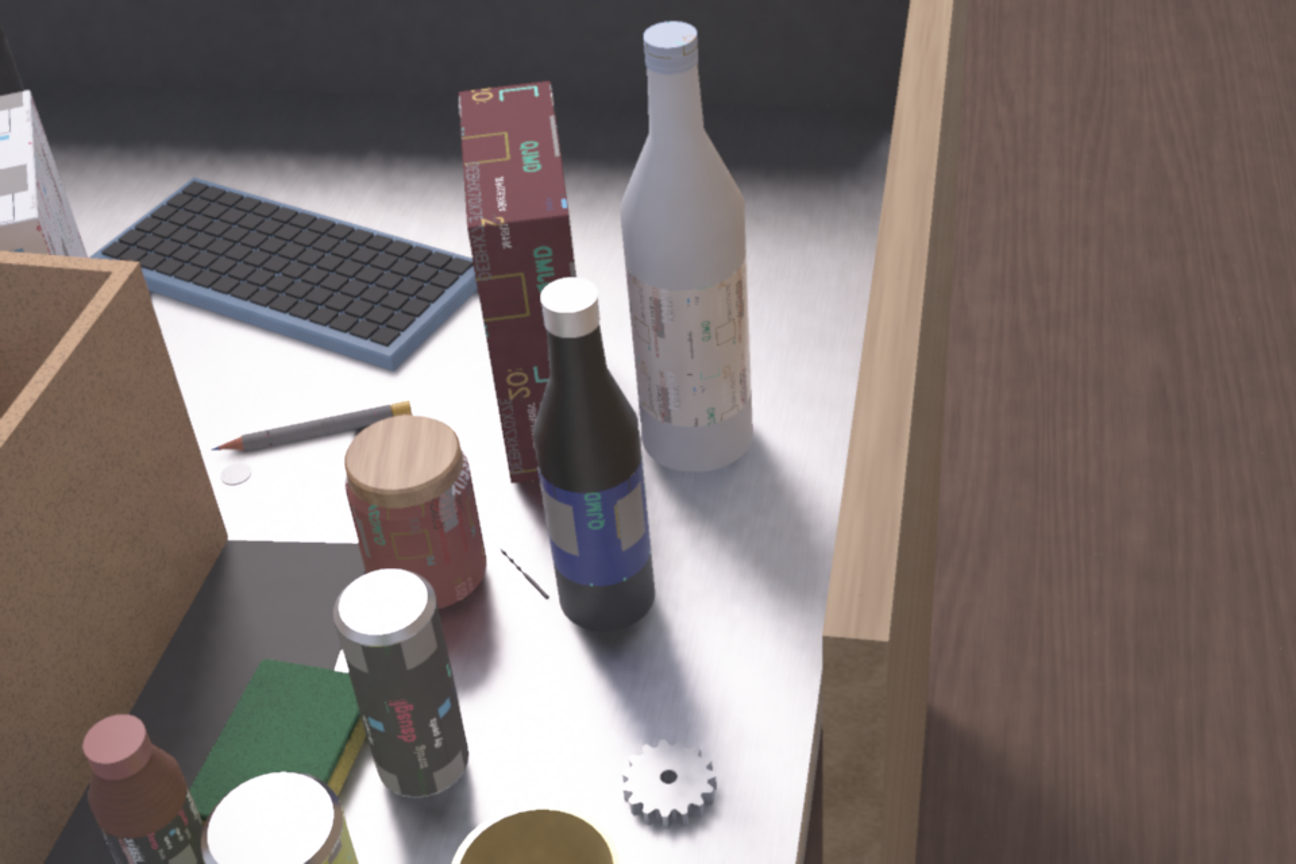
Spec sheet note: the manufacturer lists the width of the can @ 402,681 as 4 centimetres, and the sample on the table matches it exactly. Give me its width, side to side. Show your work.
Actual span = 4.0 cm (from the question)
So the width is 4.0 cm.
